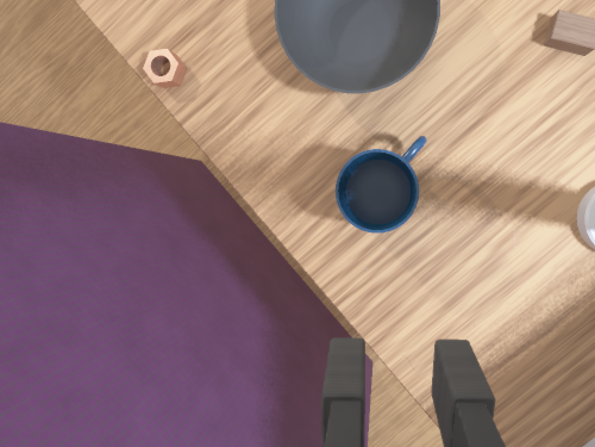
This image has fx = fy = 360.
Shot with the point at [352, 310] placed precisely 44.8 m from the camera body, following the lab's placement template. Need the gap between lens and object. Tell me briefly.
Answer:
That 44.8 m doesn't fit this picture. I'd estimate 44.8 cm.
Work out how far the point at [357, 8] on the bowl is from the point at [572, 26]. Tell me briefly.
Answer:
Around 24.7 cm.
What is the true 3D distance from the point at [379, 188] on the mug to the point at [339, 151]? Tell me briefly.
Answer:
Roughly 6.7 cm in a straight line.
